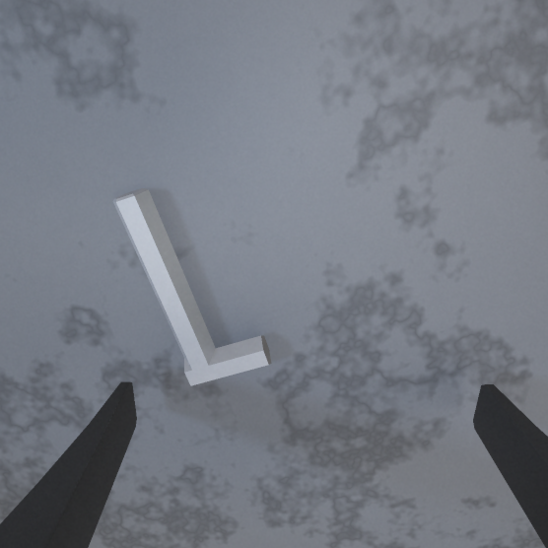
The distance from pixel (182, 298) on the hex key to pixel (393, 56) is 0.067 m.
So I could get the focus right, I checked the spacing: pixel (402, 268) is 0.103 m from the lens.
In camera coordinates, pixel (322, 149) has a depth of 0.093 m.
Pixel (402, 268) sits 0.103 m from the camera.
